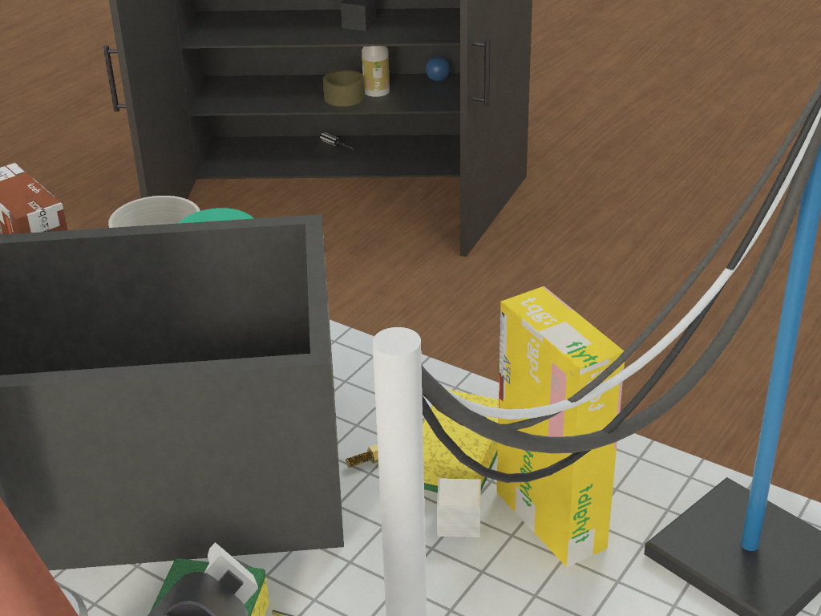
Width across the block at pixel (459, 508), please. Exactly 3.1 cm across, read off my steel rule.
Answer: In reality, the block at pixel (459, 508) is 3.1 cm wide.
